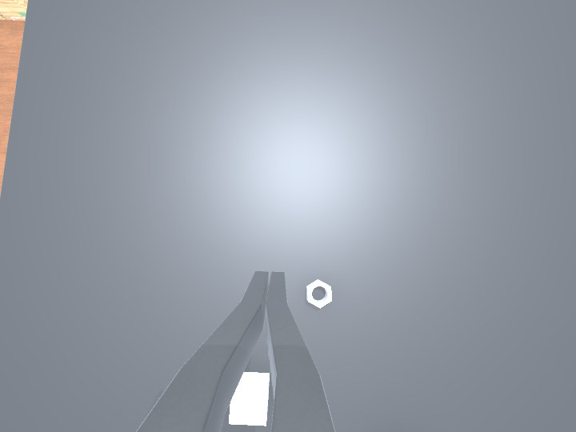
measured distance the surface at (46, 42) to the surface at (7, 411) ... 12 inches
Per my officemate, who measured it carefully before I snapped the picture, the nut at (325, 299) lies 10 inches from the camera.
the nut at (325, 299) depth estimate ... 10 inches
